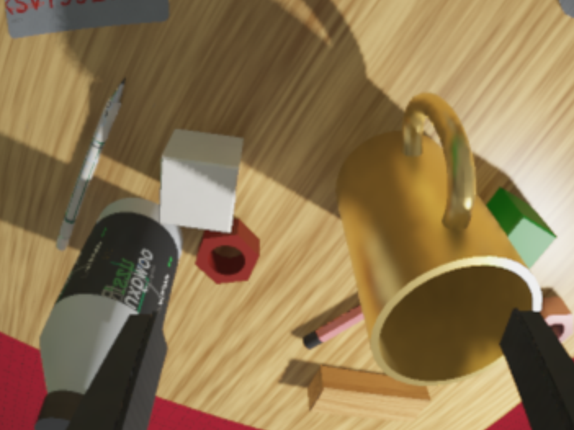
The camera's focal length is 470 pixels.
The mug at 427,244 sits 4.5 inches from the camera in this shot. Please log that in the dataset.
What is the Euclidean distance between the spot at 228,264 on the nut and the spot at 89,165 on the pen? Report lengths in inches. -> 2.8 inches
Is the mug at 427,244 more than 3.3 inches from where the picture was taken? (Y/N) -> Y
